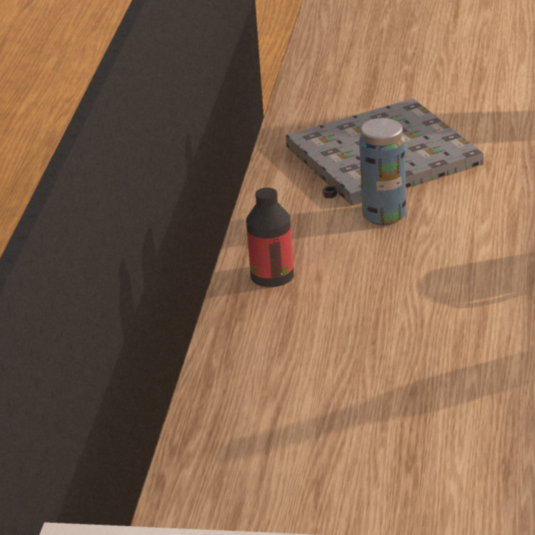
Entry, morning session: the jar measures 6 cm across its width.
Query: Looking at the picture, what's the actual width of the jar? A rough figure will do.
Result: 6 cm.
